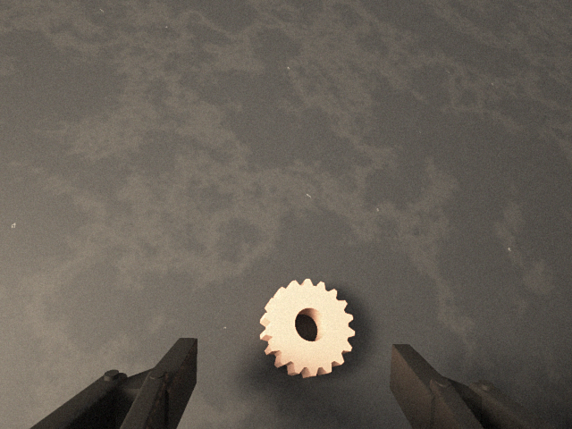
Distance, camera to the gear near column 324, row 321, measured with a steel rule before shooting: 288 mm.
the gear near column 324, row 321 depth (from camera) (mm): 288
